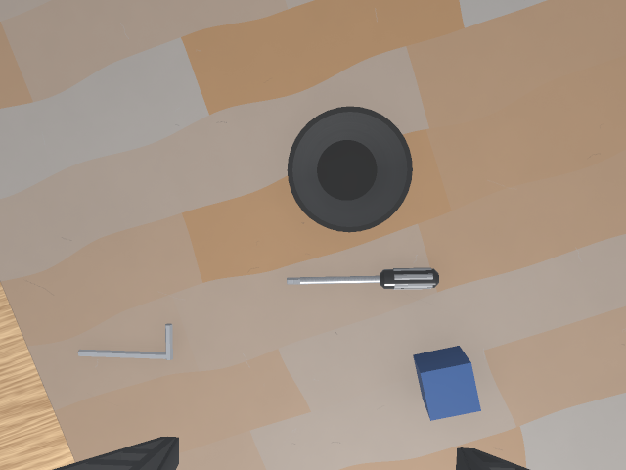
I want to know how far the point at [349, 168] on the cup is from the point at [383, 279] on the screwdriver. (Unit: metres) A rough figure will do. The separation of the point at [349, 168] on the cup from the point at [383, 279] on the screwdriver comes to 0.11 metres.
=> 0.11 metres
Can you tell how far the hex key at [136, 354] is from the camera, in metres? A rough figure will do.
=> 0.52 metres
